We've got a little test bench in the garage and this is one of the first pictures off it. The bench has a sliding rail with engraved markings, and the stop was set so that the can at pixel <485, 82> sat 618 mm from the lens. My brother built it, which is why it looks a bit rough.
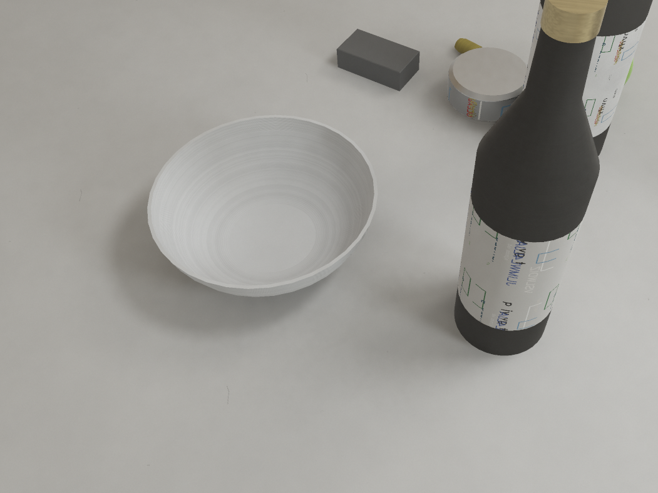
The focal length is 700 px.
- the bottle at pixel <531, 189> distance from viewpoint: 356 mm
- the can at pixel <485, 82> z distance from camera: 618 mm
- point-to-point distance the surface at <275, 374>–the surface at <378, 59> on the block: 325 mm
